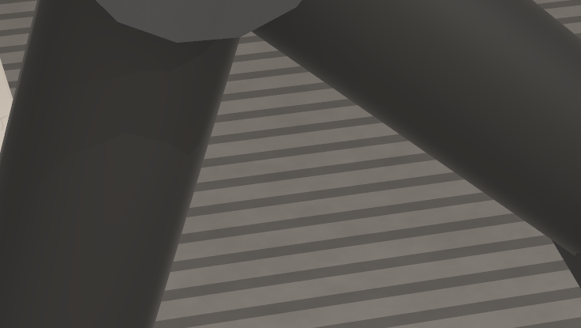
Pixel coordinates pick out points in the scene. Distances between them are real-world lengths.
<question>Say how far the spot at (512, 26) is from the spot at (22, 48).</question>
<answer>roughly 210.6 centimetres</answer>
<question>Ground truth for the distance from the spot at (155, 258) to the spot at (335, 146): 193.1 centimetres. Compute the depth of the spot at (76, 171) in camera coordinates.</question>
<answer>roughly 55.4 centimetres</answer>
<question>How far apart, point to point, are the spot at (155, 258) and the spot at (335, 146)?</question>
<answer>193.1 centimetres</answer>
